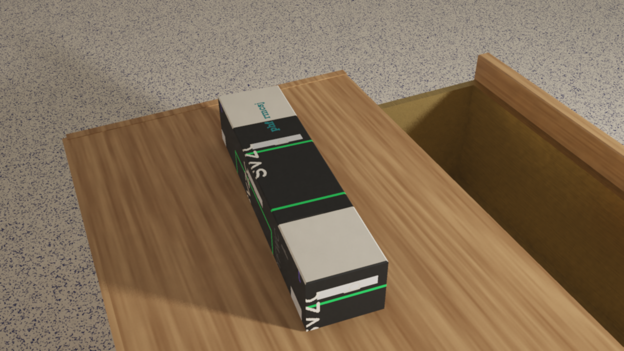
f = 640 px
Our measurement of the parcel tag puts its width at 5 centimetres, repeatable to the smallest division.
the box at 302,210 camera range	36 centimetres
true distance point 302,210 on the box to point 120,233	12 centimetres
